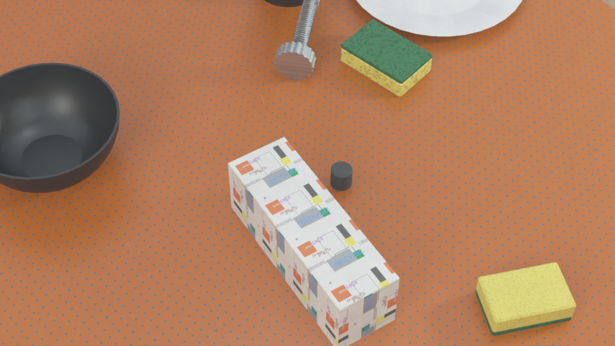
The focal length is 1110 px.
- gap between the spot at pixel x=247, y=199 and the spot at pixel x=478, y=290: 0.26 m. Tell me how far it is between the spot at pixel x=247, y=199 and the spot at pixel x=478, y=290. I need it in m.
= 0.26
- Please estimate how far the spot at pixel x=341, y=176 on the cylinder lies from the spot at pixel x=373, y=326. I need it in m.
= 0.189
